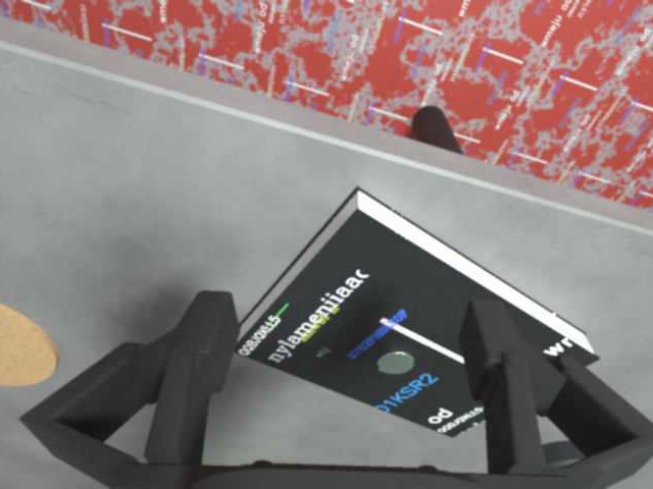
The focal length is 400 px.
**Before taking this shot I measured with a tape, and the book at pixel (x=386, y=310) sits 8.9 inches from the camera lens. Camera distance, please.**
Depth: 8.9 inches.

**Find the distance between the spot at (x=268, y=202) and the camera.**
That's 8.2 inches.

